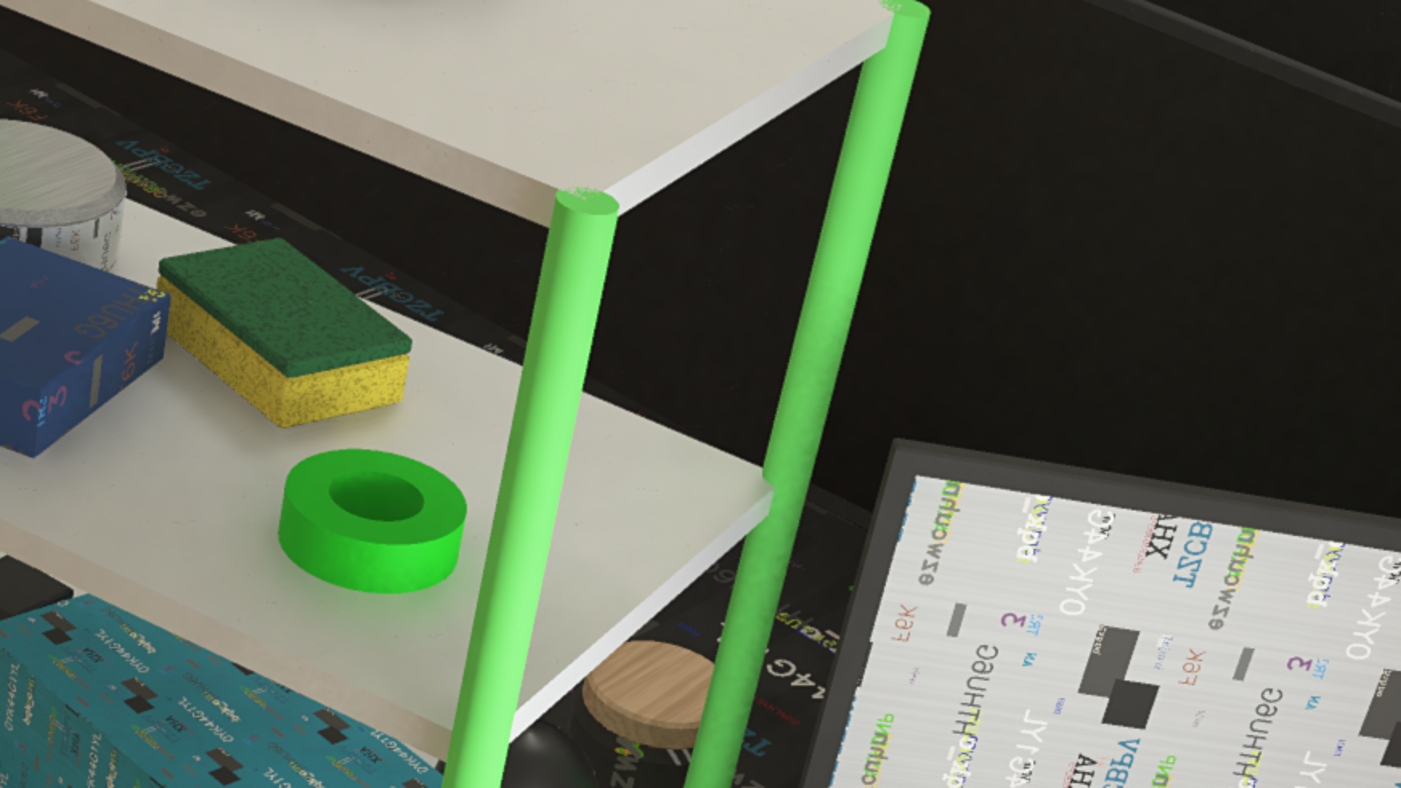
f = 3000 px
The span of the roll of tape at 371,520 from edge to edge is 5.9 cm.
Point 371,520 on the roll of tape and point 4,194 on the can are 21.9 cm apart.
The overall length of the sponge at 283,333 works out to 9.3 cm.
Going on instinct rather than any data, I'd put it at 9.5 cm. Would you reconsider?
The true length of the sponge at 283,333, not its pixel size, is 9.3 cm.
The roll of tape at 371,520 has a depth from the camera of 98 cm.
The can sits 109.1 cm from the camera.
